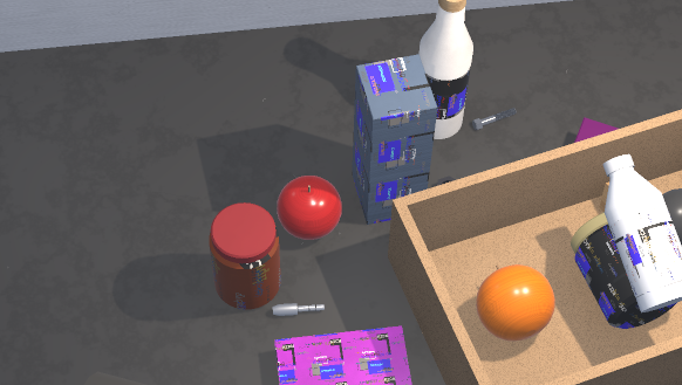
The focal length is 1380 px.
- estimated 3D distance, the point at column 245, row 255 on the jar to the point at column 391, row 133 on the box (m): 0.2
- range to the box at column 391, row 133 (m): 1.43
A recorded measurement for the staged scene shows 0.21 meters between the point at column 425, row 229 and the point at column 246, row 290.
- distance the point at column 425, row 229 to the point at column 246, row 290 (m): 0.21
